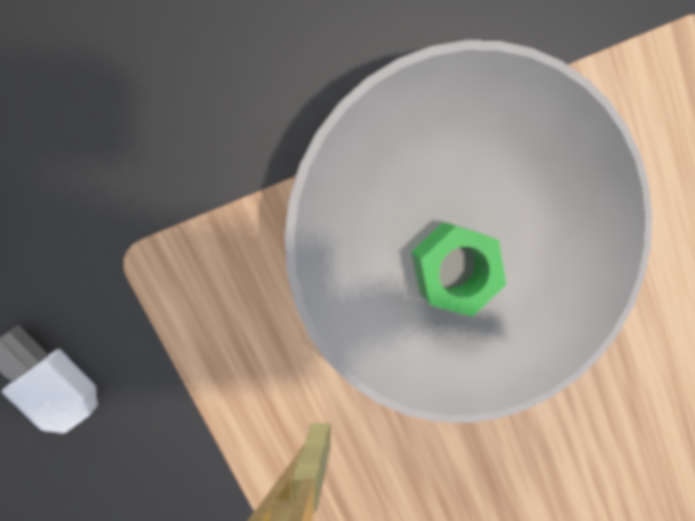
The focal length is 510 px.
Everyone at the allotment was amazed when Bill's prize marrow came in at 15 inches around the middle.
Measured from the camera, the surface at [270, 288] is 8.3 inches away.
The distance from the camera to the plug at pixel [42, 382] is 7.7 inches.
